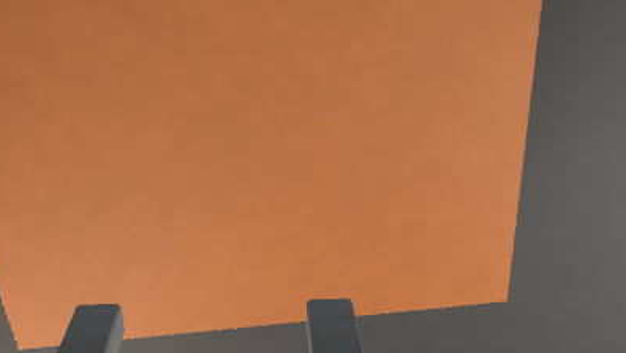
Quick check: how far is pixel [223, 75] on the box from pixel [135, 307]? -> 10.9 centimetres
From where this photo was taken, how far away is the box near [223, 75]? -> 19.8 centimetres
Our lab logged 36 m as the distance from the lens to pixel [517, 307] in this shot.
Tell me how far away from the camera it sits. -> I think there's been a mix-up: it looks like 35.5 centimetres, not 36 m.
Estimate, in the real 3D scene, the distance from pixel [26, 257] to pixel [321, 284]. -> 12 centimetres
